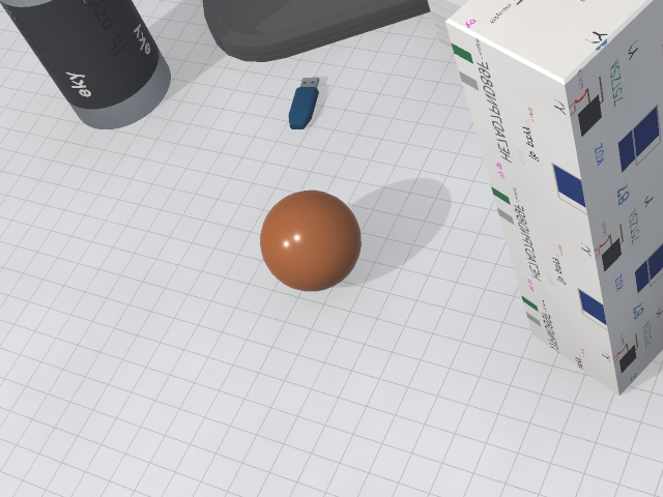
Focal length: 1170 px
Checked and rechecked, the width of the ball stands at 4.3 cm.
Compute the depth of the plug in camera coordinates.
58.3 cm.

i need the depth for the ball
48.8 cm.

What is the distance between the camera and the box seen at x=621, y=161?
35.5 cm.

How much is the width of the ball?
4.3 cm.

